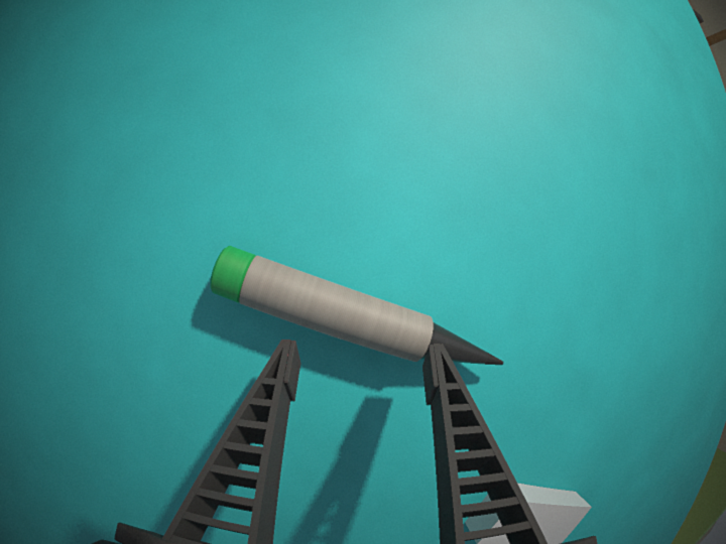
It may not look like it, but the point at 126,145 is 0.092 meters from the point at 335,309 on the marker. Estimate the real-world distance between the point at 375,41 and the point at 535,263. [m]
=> 0.097 meters
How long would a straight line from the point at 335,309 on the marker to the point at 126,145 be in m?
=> 0.092 meters
